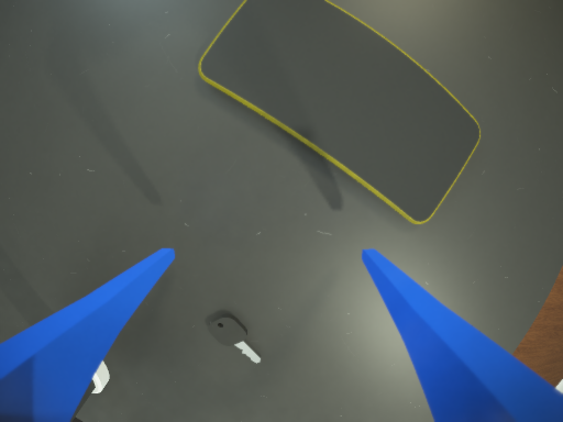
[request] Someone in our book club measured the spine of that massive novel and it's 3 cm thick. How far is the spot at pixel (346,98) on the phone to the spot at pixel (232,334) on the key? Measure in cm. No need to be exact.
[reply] 16 cm
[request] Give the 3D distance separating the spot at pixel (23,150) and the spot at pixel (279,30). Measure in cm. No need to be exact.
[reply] 22 cm
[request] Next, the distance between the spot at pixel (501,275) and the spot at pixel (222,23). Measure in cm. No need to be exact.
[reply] 25 cm
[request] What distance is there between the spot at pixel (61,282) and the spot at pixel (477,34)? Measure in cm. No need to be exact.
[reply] 37 cm
